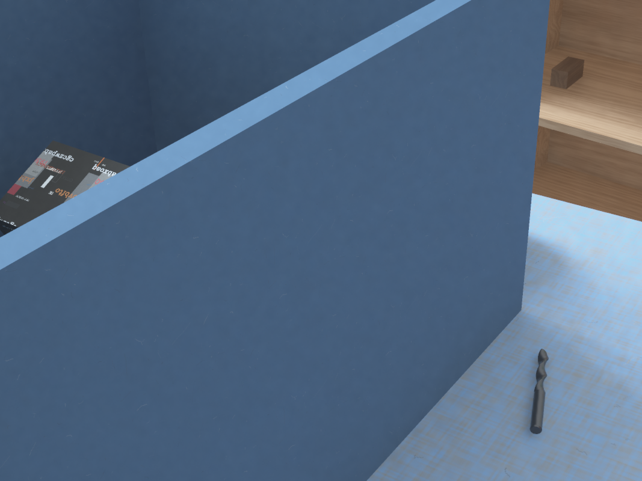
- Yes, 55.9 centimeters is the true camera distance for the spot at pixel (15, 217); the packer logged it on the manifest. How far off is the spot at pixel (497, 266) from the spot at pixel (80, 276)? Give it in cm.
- 32.2 centimeters
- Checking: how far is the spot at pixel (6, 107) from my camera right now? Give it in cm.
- 61.4 centimeters
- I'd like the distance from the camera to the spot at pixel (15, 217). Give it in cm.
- 55.9 centimeters
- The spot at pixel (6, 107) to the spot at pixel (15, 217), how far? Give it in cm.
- 9 centimeters
